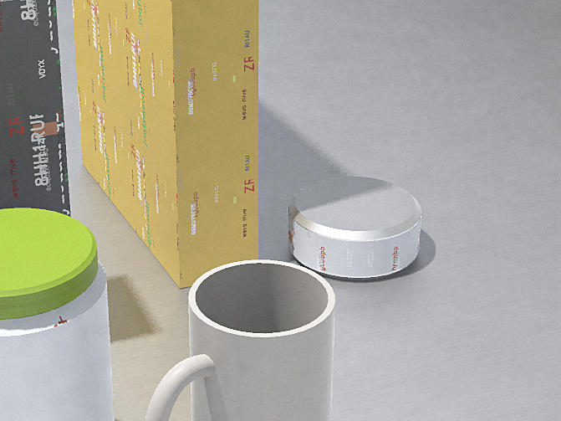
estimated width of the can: 83 millimeters.
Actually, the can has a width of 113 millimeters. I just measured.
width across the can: 113 millimeters.
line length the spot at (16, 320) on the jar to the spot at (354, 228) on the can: 403 millimeters.
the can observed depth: 1075 millimeters.
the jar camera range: 763 millimeters.
